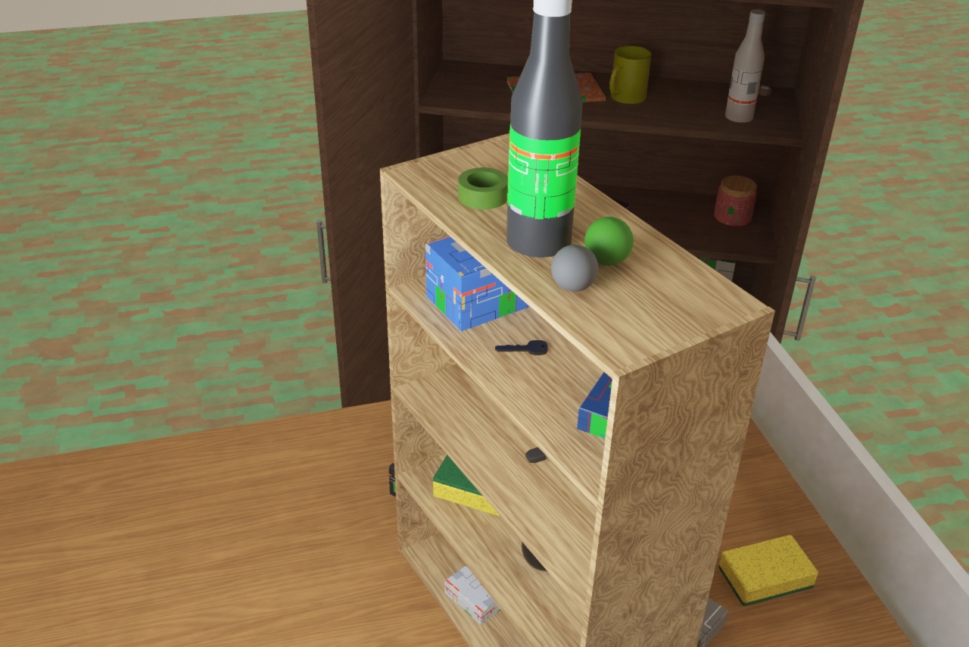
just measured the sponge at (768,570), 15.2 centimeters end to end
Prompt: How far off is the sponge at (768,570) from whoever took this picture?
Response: ~179.2 centimeters.

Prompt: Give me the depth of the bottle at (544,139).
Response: ~113.5 centimeters.

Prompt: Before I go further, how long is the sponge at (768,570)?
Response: 15.2 centimeters.

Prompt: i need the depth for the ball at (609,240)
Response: ~117.8 centimeters.

